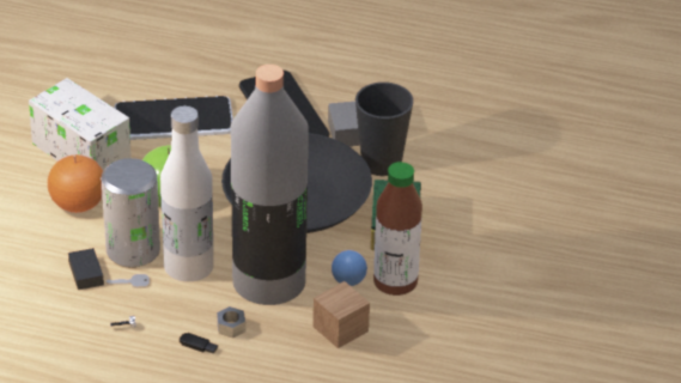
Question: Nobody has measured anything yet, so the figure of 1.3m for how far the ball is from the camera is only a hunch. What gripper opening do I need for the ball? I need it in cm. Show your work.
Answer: Distance ≈ 284.5 cm
Edge pixels: (332, 268), (366, 268)
Size in the image = 366 − 332 = 34 px
Focal length ≈ 2410 px
Actual size = distance × size in the image ÷ focal length = 284.5 × 34 ÷ 2410 = 4.0 cm
